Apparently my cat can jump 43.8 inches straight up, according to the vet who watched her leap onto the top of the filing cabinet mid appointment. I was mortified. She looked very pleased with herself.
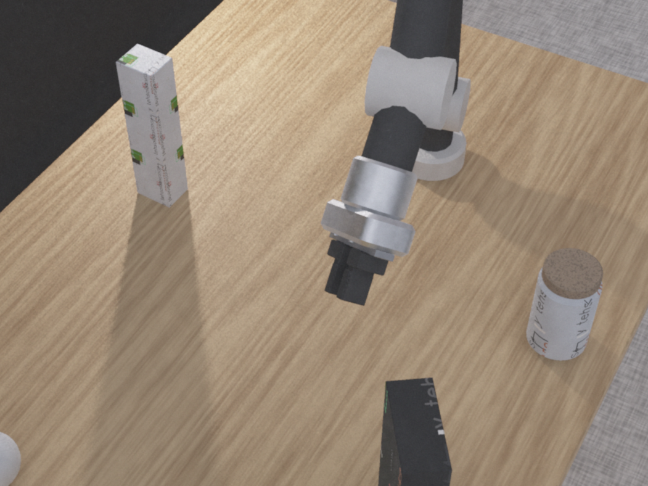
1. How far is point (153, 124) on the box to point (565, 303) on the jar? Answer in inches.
That's roughly 18.7 inches.
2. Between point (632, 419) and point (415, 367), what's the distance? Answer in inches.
I get 37.8 inches.
